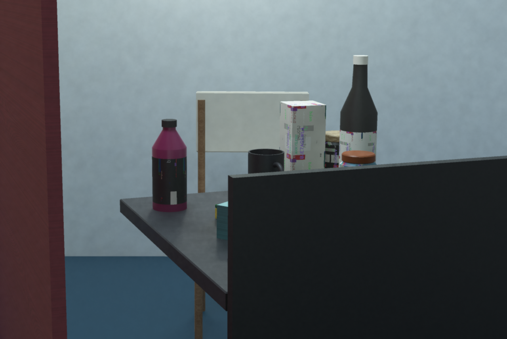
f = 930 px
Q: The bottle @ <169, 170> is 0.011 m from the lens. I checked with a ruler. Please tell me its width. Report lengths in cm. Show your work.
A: 0.011 m can't be right, so I'll go by the picture.
Depth ~ 183.5 cm
Endpoints: (152, 165), (186, 165)
Size in pixels = 186 - 152 = 34 px
Physical size = depth * size in pixels / focal length = 183.5 * 34 / 930 = 6.7 cm
